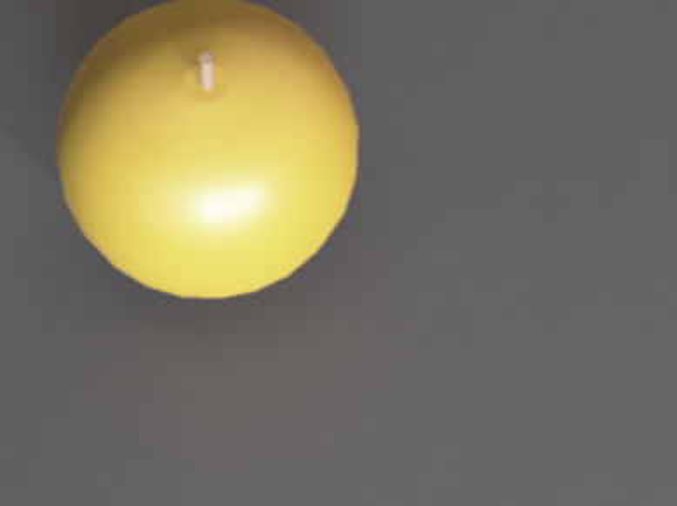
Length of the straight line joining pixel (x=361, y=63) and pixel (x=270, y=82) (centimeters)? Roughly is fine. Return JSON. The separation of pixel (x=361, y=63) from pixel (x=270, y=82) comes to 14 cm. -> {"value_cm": 14}
